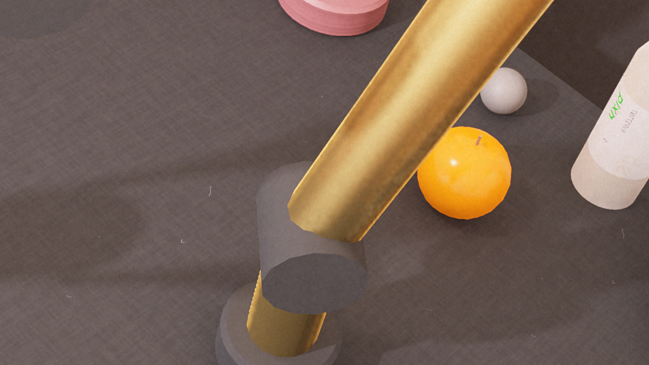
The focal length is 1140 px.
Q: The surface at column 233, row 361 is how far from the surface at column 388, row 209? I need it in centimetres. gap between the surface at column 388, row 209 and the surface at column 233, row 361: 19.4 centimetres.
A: 19.4 centimetres
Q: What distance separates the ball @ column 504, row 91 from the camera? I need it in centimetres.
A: 89.8 centimetres
